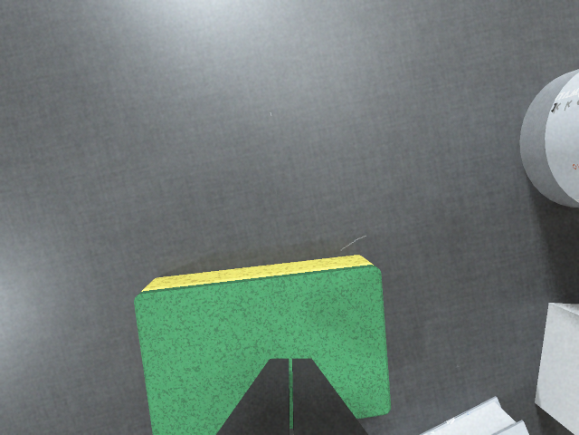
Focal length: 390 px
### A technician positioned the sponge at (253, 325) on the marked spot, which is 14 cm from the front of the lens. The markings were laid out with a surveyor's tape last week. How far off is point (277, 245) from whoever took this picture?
16.4 cm

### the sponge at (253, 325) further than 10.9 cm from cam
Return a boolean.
true

